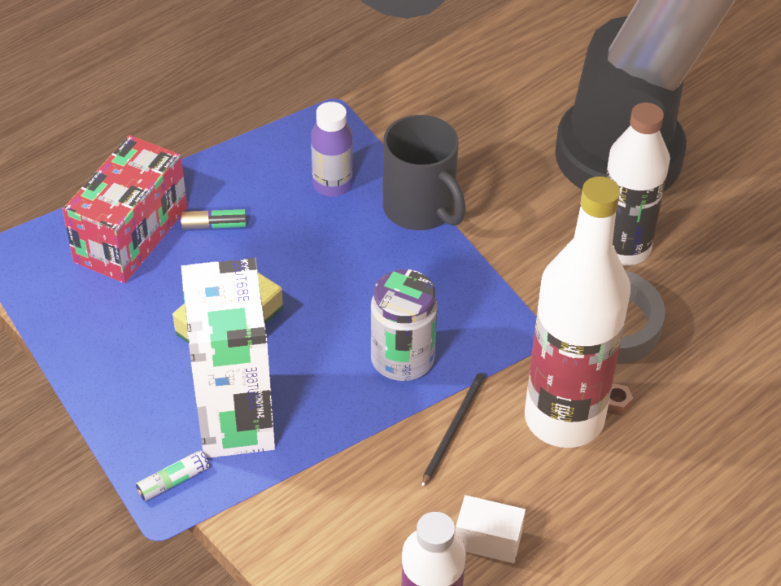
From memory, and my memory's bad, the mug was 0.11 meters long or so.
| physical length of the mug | 0.12 meters |
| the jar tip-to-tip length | 0.11 meters |
